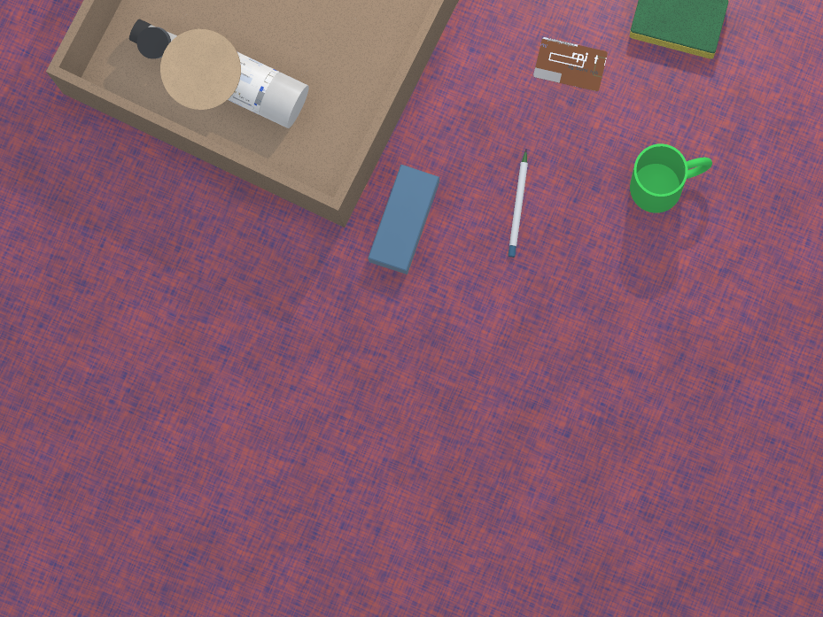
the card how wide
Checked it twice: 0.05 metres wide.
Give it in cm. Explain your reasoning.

True size ≈ 5.0 cm (your figure)
There's nothing to calculate: the width is 5.0 cm.
